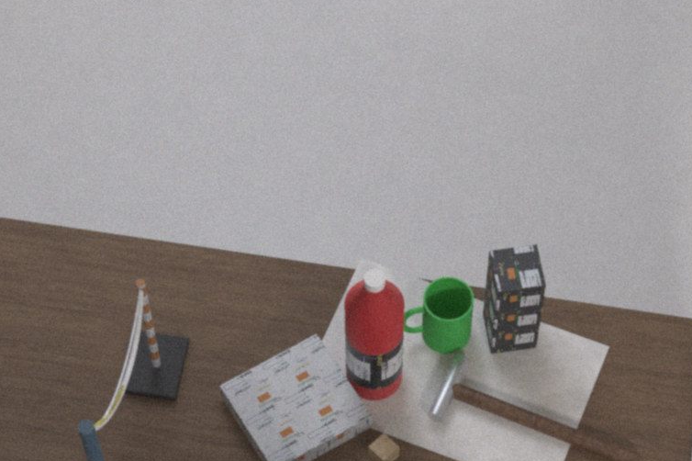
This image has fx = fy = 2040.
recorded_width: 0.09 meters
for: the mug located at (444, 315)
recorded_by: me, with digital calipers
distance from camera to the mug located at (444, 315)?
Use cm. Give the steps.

True span = 9.0 cm (given)
Opposite edges: (423, 298), (470, 330)
Span in the image = sqrt((470 - 423)**2 + (330 - 298)**2) = 57 px
Distance = focal length * true span / span in the image = 2040 * 9.0 / 57 = 322.1 cm
